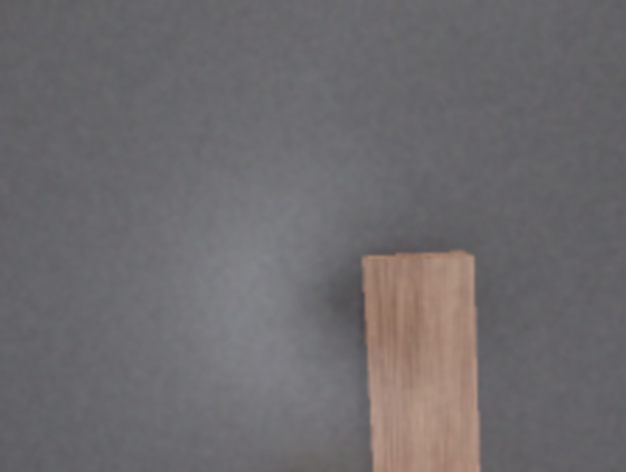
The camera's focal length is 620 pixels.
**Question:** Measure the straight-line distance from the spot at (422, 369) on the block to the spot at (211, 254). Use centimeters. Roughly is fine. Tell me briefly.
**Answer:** Approximately 9 cm.

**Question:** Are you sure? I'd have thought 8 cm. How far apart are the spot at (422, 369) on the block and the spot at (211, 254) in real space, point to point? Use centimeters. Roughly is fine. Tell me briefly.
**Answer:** They're about 9 cm apart.

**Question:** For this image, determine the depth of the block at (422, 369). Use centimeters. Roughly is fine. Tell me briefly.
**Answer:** Estimated at 21 cm.

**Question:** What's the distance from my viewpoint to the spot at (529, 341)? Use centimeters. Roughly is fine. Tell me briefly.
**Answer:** Around 23 cm.

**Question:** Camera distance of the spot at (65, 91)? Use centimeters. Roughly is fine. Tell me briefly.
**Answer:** Its depth is about 24 cm.

